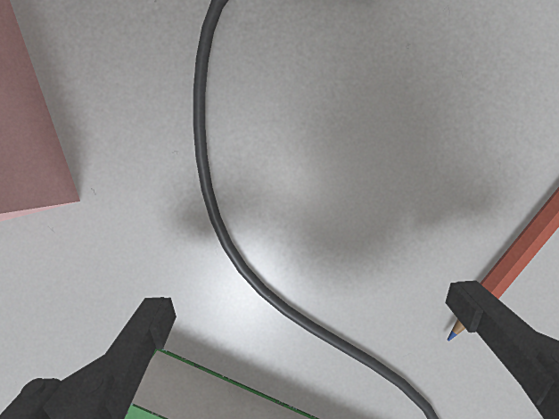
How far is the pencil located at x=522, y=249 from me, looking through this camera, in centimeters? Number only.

13

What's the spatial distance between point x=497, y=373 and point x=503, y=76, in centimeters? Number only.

15.7

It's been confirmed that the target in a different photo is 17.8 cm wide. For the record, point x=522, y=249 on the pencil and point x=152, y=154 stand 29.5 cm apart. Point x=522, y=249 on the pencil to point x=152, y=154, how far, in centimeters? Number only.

29.5

